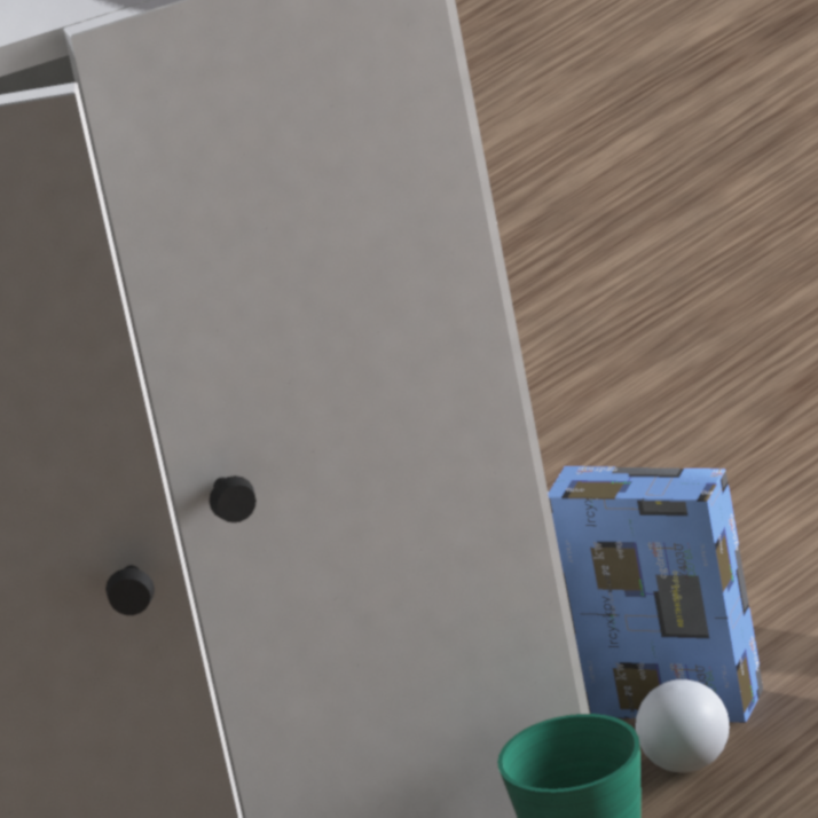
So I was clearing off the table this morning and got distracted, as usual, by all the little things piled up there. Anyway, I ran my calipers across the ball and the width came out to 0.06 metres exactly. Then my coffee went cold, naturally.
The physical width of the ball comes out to 0.06 metres.
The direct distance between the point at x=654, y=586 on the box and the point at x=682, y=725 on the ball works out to 0.1 metres.
